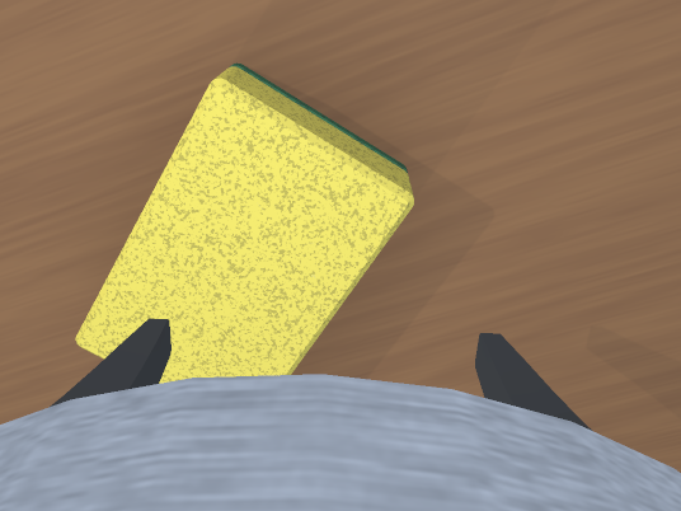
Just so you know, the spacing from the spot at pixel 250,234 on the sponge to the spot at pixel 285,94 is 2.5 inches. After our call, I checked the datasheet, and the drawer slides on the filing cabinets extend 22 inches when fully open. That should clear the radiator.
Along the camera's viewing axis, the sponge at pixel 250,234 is 10.2 inches out.
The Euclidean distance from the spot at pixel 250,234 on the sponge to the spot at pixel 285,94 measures 2.5 inches.
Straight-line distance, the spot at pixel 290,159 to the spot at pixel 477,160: 3.7 inches.
